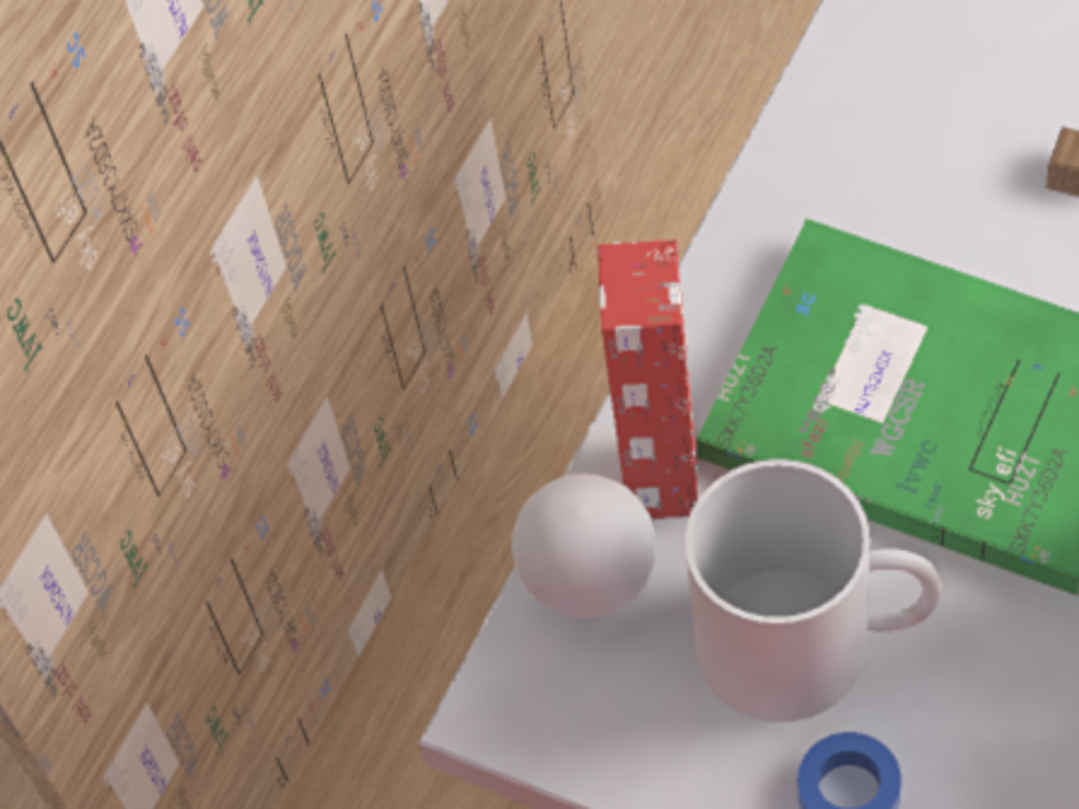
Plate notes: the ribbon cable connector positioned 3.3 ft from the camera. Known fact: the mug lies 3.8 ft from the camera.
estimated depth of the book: 3.9 ft.
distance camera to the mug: 3.8 ft.
